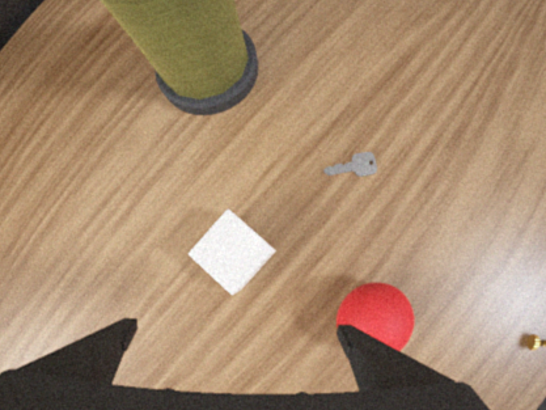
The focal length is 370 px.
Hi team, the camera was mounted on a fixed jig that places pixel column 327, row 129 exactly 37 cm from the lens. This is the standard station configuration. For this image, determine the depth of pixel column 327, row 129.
37 cm
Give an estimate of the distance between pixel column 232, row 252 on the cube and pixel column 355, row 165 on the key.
14.9 cm
